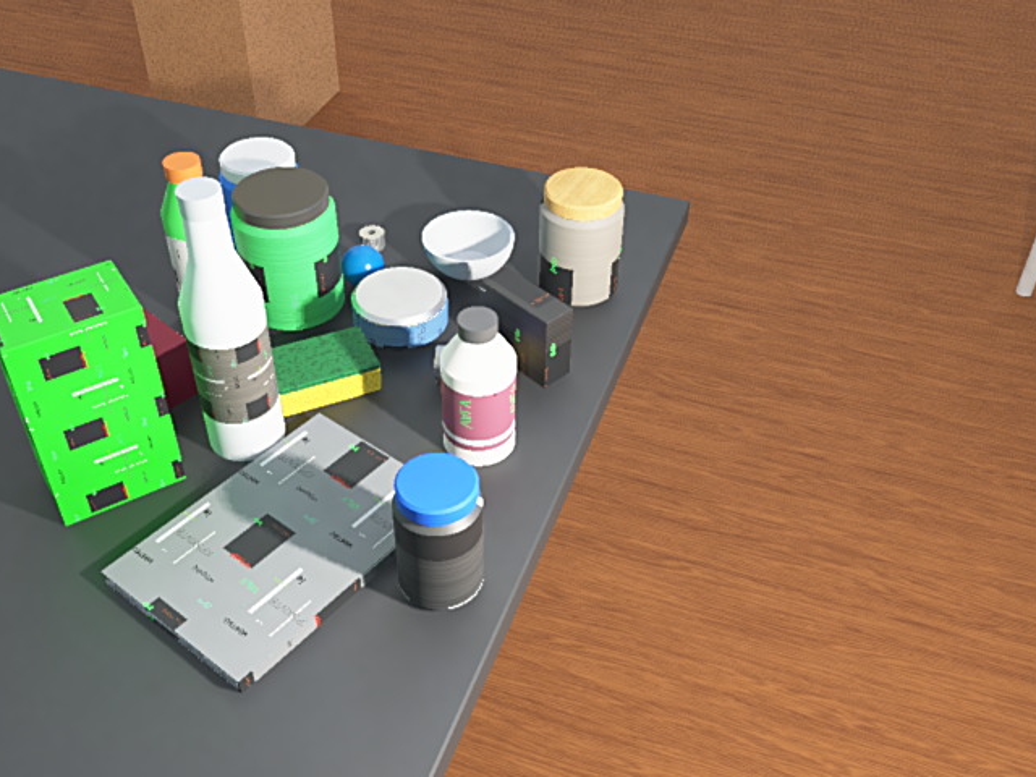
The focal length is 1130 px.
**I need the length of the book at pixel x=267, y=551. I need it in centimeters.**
about 21.2 cm

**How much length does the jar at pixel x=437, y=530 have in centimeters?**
about 11 cm

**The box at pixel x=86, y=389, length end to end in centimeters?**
about 17.7 cm

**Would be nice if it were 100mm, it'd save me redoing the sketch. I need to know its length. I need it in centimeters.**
about 17.7 cm

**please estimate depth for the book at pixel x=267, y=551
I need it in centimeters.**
about 81.1 cm

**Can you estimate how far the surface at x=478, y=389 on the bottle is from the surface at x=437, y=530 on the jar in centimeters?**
about 14.5 cm

